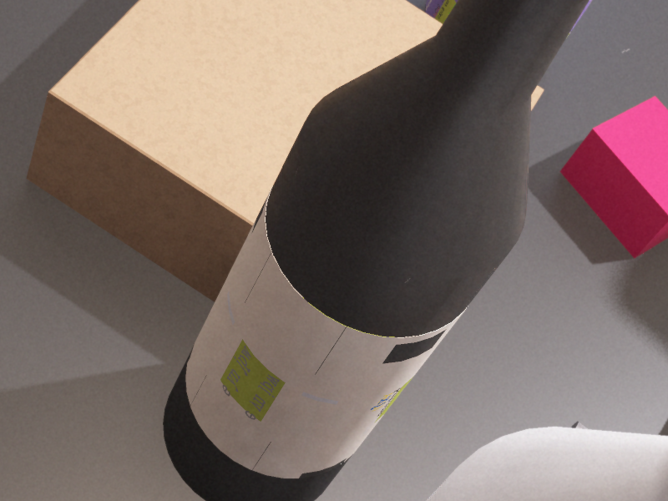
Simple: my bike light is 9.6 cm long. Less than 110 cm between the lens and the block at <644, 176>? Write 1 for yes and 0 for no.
1
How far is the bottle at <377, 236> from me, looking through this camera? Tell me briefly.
The bottle at <377, 236> is at a depth of 41.4 cm.
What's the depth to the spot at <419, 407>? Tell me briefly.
The scene depth at the spot at <419, 407> is 62 cm.
